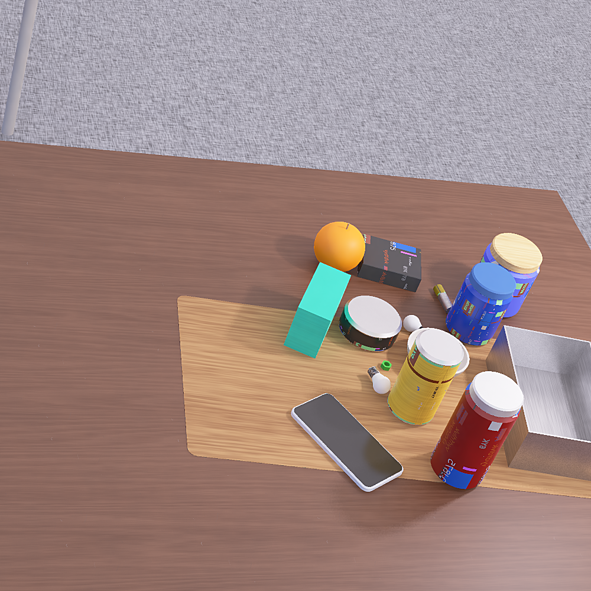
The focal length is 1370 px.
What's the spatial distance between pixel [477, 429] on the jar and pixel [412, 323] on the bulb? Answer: 0.3 metres
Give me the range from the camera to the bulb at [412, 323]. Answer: 1.96 metres
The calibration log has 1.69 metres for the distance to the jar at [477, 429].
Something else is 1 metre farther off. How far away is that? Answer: 2.69 metres
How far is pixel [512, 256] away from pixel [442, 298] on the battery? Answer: 0.12 metres
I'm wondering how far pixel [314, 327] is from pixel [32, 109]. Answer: 1.69 metres
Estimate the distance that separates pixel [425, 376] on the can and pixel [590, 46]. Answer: 2.93 metres
